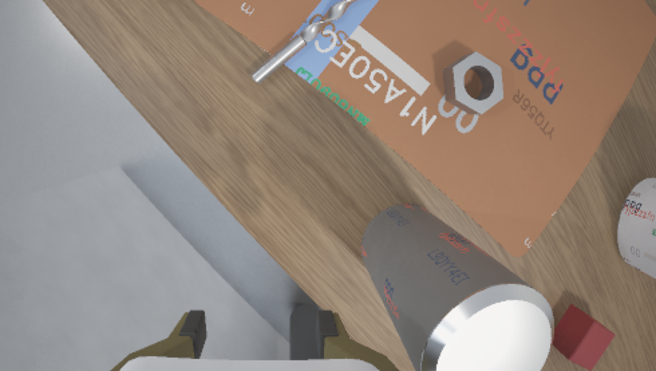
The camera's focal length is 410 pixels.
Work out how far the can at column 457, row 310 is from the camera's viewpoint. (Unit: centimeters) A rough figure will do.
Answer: Approximately 12 centimetres.
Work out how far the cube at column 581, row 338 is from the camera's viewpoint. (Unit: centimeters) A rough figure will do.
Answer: The cube at column 581, row 338 sits about 25 centimetres away.
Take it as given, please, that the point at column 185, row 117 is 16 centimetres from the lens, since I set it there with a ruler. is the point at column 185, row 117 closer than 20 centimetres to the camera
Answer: yes
